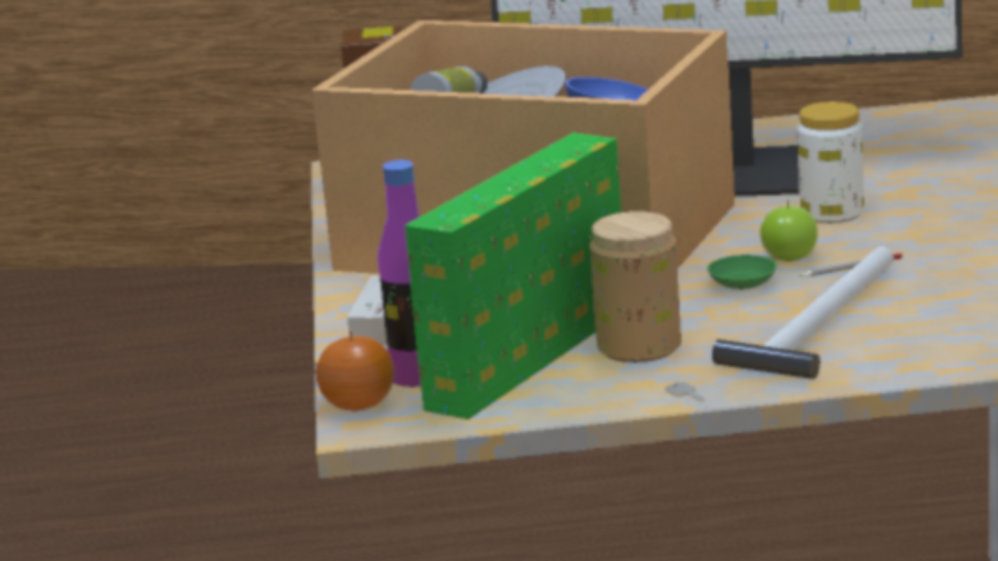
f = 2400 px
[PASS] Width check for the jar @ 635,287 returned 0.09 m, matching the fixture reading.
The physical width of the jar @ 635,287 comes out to 0.09 m.
